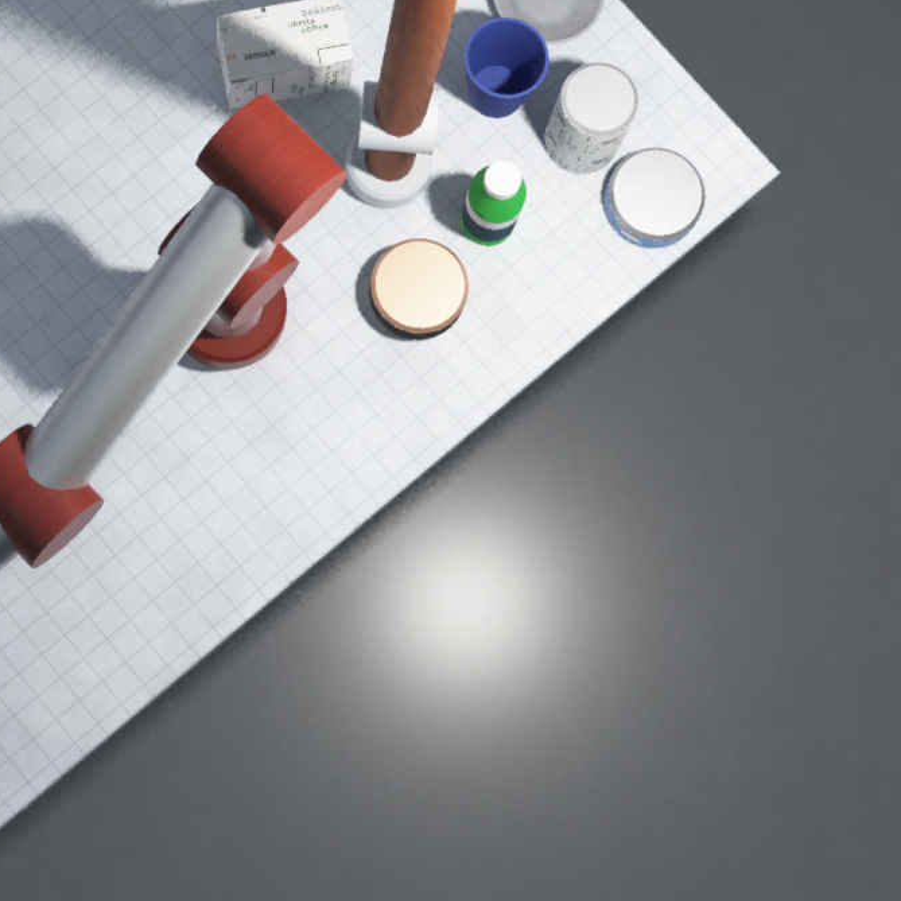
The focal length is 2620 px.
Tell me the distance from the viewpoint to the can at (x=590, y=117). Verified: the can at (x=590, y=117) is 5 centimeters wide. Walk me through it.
True size = 5.0 cm (your figure)
Edges: (556, 101), (624, 134)
Size in the image = √((624 - 556)² + (134 - 101)²) = 76 px
Depth = focal length · true size / size in the image = 2620 · 5.0 / 76 = 172.4 cm
